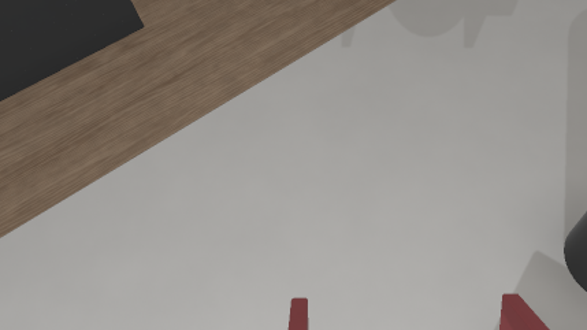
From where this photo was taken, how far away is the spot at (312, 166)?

The camera is 33 cm from the spot at (312, 166).

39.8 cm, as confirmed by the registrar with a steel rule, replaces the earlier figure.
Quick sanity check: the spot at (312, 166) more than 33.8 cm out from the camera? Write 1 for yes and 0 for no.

1

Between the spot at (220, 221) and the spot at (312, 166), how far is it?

9.7 cm

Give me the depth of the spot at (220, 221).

38 cm from the camera.

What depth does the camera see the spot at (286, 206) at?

That's 38.1 cm.

